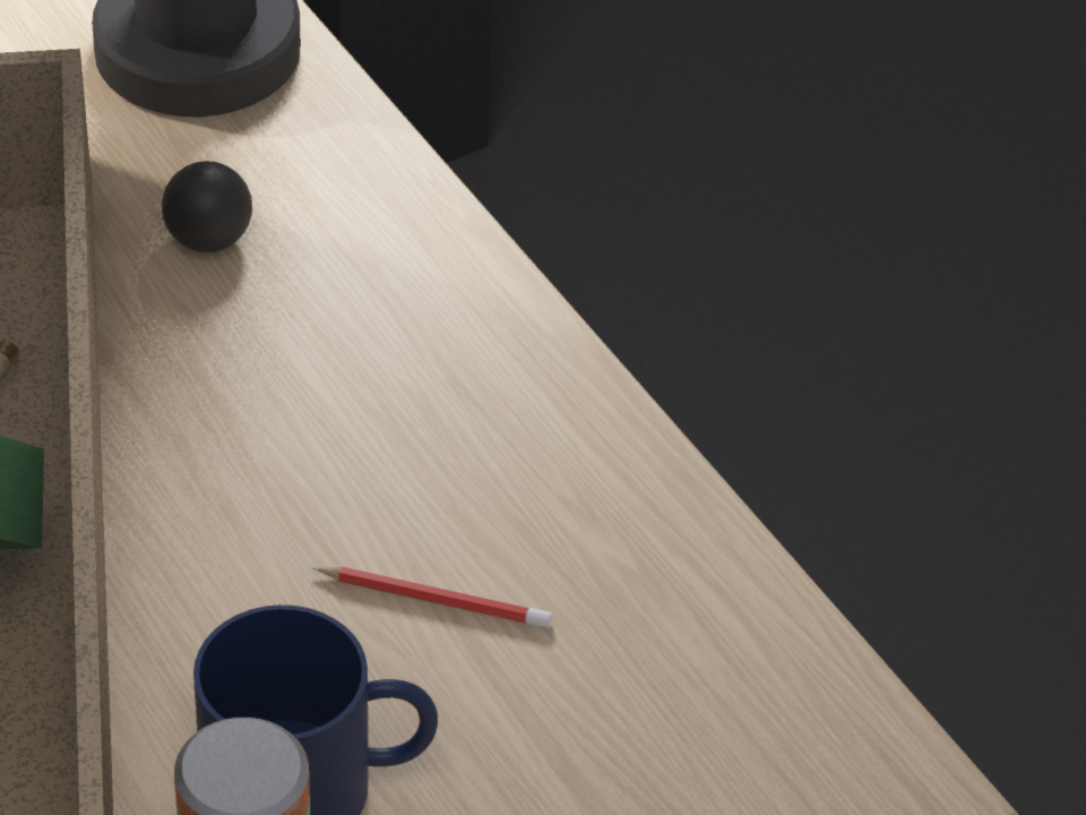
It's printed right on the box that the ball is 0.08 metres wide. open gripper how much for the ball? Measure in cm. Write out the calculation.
Actual size = 8.0 cm (given)
There's nothing to calculate: the width is 8.0 cm.
